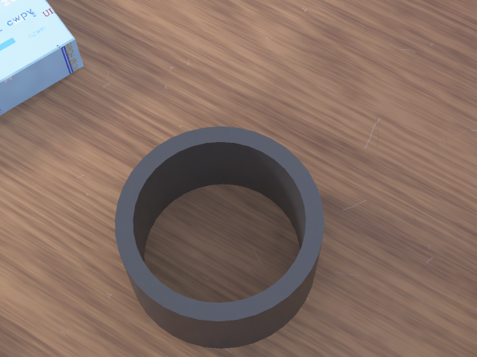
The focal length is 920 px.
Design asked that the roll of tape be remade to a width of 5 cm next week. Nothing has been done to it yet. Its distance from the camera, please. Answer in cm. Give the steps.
Real span ≈ 9.1 cm
Edges: (126, 272), (321, 198)
Span in pixels = √((321 - 126)² + (272 - 198)²) = 209 px
Distance = focal length · real span / span in pixels = 920 · 9.1 / 209 = 40.1 cm
